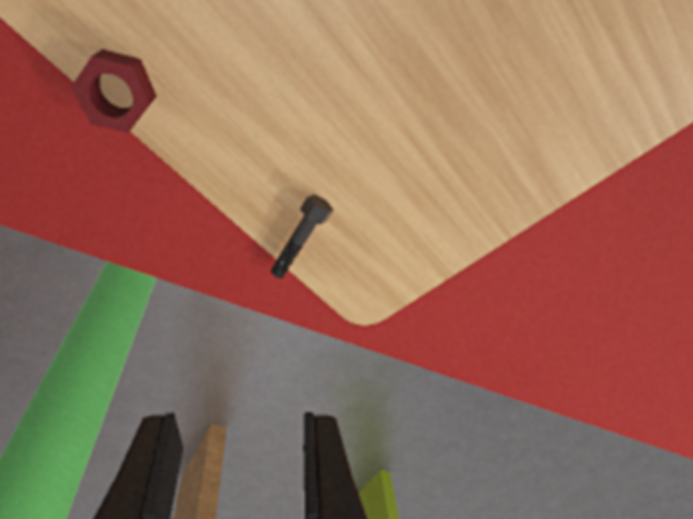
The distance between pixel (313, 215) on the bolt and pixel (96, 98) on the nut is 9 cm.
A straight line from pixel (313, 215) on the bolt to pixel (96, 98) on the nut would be 9 cm long.
